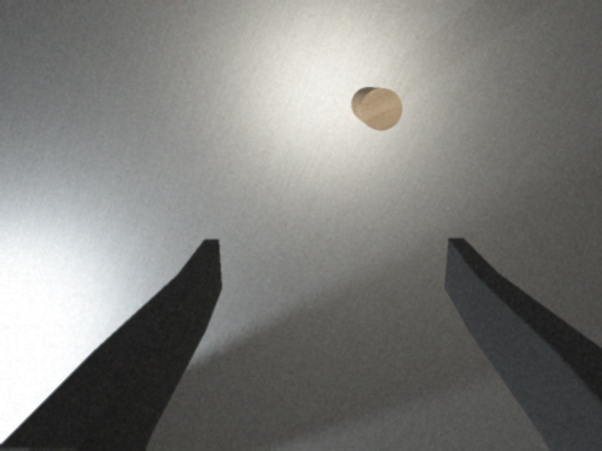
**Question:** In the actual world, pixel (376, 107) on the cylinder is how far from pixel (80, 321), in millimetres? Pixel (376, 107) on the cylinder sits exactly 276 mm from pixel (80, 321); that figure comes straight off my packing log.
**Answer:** 276 mm

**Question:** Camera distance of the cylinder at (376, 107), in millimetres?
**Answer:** about 287 mm

